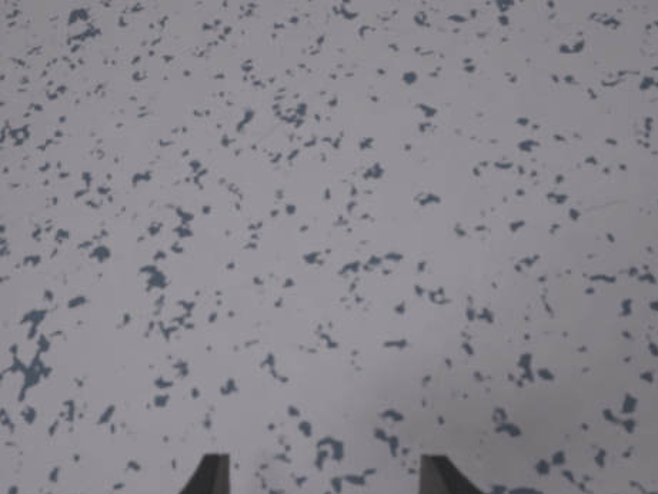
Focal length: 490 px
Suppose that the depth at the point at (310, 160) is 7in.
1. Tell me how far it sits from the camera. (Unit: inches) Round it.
7
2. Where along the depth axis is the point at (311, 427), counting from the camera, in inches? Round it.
5
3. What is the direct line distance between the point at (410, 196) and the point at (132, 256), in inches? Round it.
4
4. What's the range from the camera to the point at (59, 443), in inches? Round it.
6
